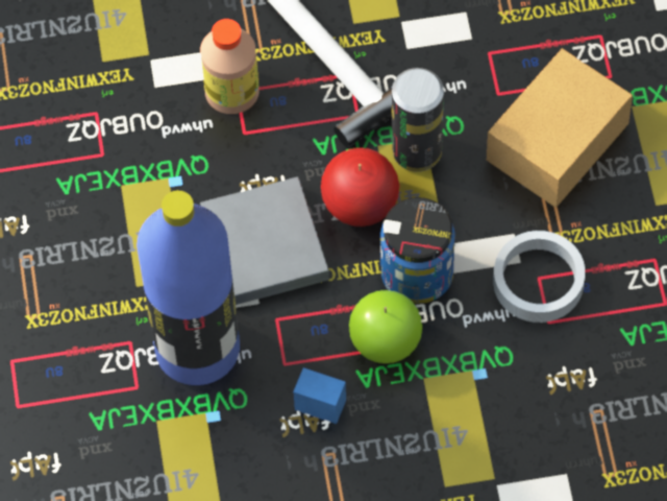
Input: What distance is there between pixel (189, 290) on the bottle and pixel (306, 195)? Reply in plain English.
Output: About 0.33 m.
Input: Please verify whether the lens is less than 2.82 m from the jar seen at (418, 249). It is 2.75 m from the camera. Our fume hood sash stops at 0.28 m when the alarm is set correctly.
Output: Yes
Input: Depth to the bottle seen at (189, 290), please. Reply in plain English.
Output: Depth: 2.62 m.
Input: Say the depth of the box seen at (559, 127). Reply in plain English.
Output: 2.85 m.
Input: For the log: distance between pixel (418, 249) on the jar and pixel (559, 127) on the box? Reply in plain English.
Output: Straight line: 0.21 m.
